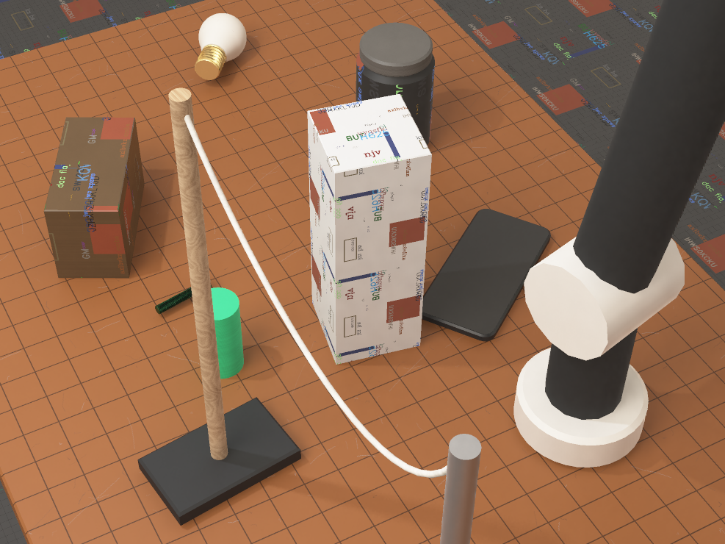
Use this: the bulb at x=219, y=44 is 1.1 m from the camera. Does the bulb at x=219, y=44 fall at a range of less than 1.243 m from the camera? Yep
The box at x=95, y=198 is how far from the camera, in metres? 0.915
